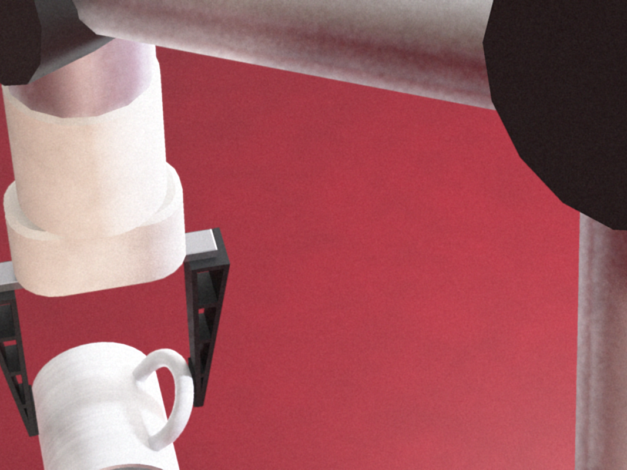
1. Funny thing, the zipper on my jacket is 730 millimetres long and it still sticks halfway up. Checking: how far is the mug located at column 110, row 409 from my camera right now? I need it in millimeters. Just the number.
1025
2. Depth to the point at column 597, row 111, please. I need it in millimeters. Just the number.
561
